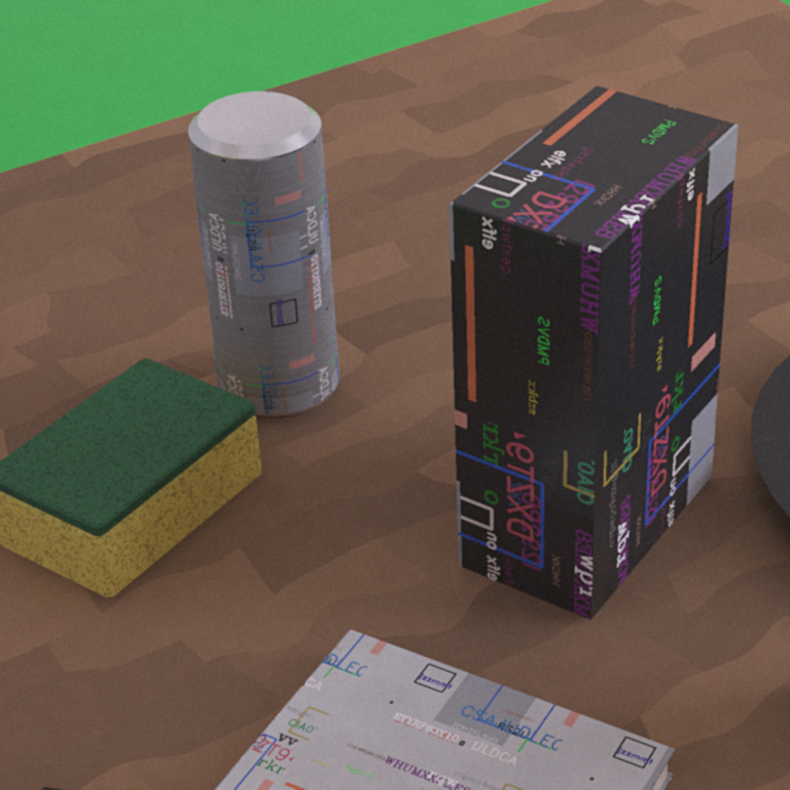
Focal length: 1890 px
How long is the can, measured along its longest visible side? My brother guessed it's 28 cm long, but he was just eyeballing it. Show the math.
Depth ≈ 79.3 cm
Opposite edges: (252, 91), (275, 417)
Span in pixels = sqrt((275 - 252)^2 + (417 - 91)^2) = 327 px
Physical span = depth * span in pixels / focal length = 79.3 * 327 / 1890 = 13.7 cm
